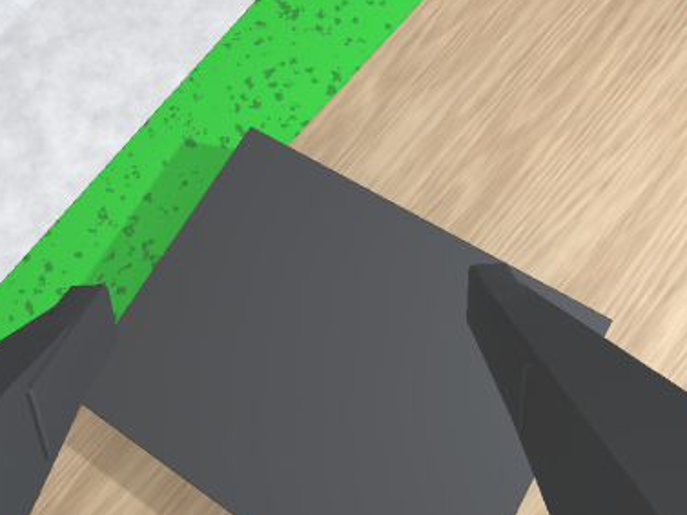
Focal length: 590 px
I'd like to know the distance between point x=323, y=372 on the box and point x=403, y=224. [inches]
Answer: 3.6 inches or so.
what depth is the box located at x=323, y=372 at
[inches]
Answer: About 12.5 inches from the camera.
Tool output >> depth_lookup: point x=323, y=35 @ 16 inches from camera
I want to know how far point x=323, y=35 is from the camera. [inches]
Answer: I'll go with the given 16 inches.
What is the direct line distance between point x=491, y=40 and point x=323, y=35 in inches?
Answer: Straight line: 4.5 inches.
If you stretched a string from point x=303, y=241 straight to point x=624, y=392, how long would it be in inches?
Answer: It comes to 9.9 inches.
